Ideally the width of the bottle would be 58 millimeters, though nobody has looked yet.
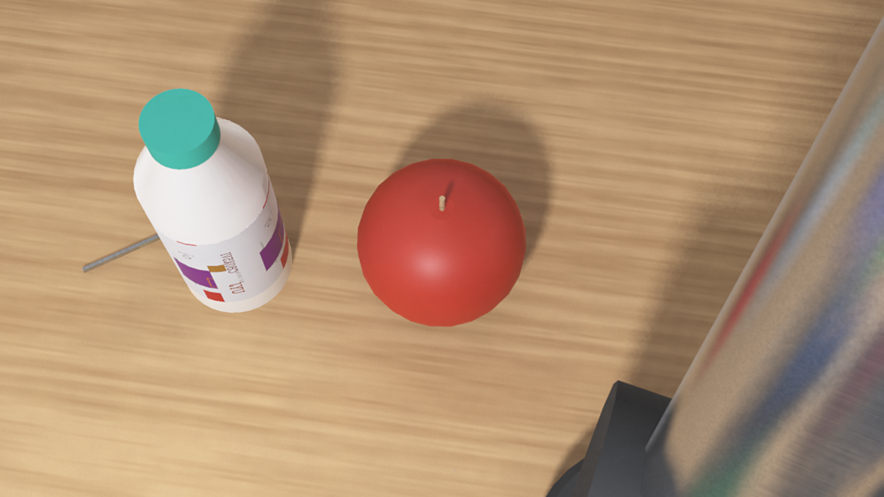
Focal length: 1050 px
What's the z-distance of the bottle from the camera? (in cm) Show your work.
Actual size ≈ 5.4 cm
Edge pixels: (155, 230), (266, 168)
Size in pixels = √((266 − 155)² + (230 − 168)²) = 127 px
Distance from the camera = focal length × actual size ÷ size in pixels = 1050 × 5.4 ÷ 127 = 44.6 cm
